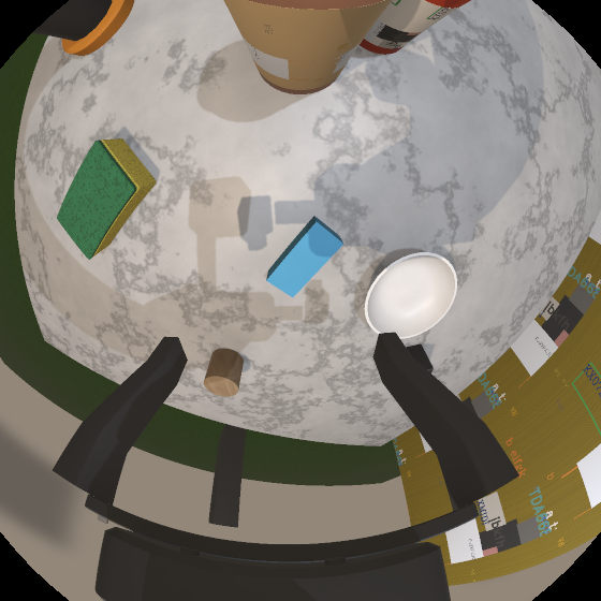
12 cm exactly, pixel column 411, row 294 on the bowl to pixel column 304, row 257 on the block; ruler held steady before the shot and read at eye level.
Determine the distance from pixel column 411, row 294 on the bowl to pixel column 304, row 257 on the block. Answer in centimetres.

12cm

